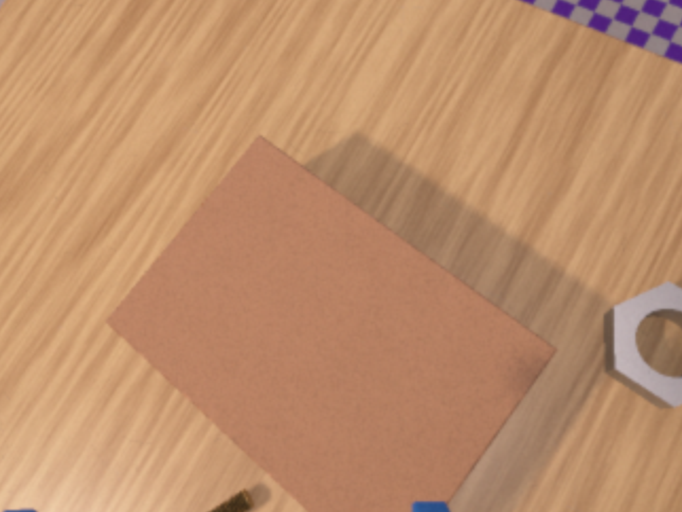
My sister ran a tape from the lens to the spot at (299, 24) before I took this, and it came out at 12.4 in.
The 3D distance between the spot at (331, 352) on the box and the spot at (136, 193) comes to 4.7 in.
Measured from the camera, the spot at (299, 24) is 12.4 in away.
